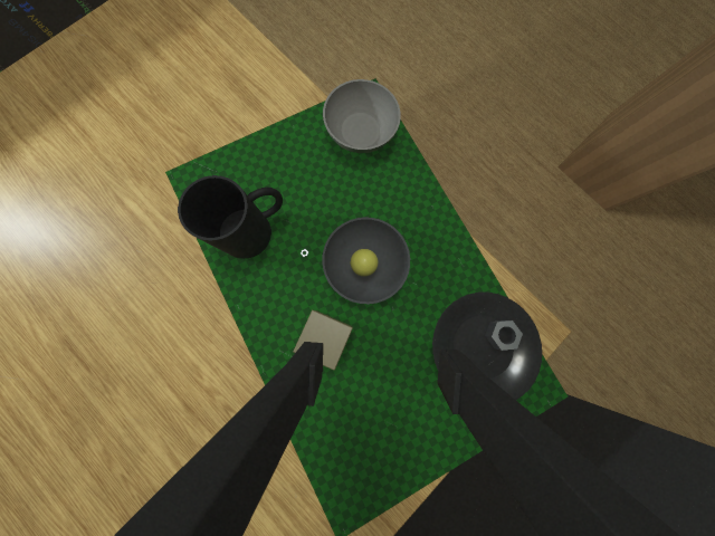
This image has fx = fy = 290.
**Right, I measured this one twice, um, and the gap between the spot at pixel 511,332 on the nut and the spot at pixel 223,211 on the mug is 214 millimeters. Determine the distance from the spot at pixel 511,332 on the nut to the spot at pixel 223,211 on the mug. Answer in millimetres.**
214 millimeters

